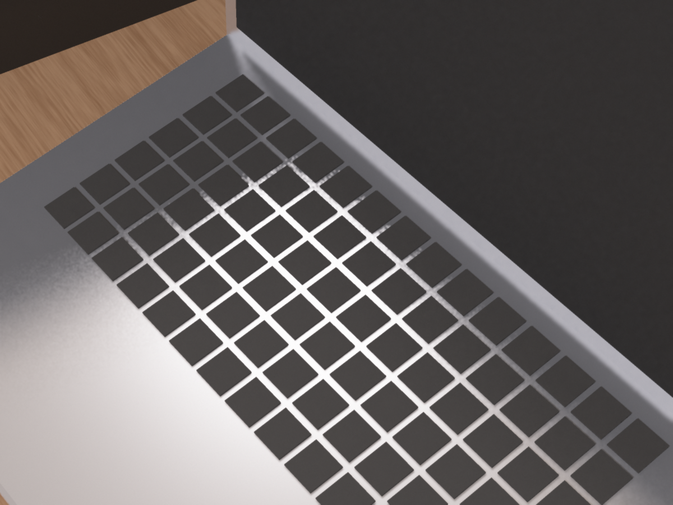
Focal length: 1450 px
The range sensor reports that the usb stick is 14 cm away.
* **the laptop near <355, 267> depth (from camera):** 60.2 cm
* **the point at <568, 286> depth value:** 56.3 cm
